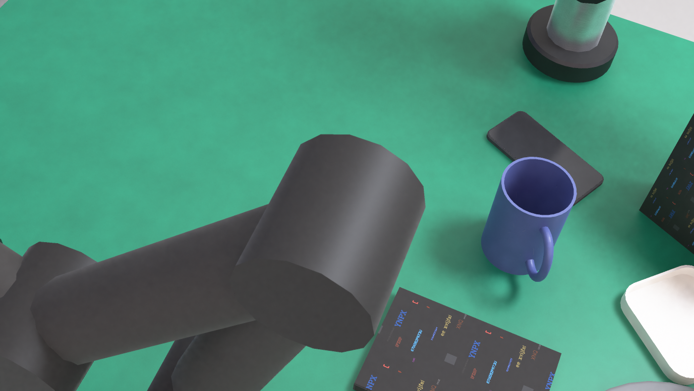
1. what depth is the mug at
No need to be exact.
96 cm
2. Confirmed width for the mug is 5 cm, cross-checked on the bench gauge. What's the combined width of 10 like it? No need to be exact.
50 cm
